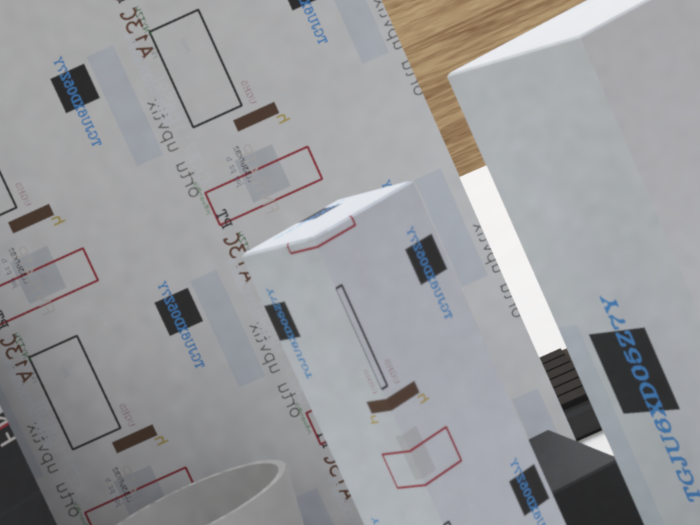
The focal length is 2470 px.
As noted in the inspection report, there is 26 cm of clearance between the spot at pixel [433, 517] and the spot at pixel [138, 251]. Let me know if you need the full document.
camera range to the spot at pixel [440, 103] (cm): 369
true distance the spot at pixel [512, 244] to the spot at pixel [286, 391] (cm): 71
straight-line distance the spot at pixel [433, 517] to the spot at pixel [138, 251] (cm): 26
